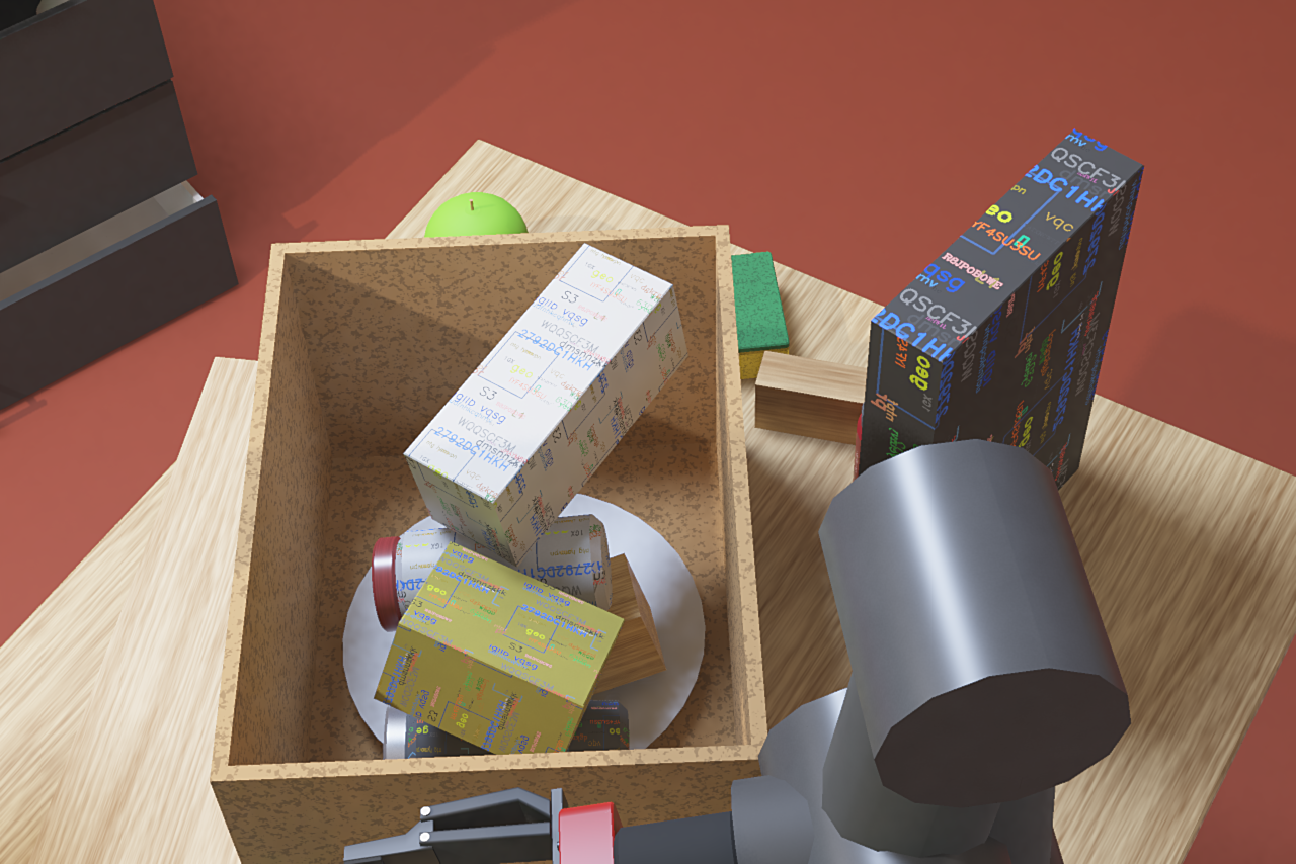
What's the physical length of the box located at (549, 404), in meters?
0.2 m
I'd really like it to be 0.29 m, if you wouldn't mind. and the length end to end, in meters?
0.2 m
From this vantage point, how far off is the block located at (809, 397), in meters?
1.5 m
